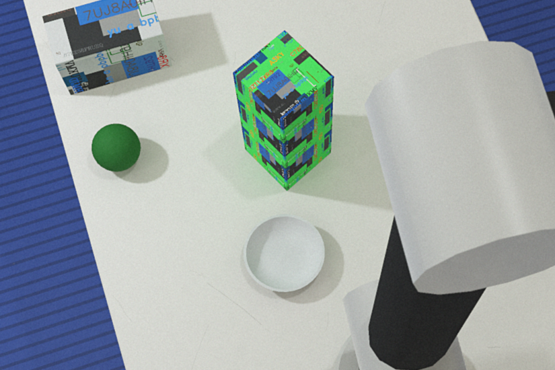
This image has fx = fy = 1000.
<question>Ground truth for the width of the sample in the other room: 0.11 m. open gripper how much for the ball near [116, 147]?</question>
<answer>0.054 m</answer>
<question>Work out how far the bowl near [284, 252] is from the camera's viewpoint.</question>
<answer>1.125 m</answer>
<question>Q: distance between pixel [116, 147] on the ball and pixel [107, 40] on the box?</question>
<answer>0.125 m</answer>
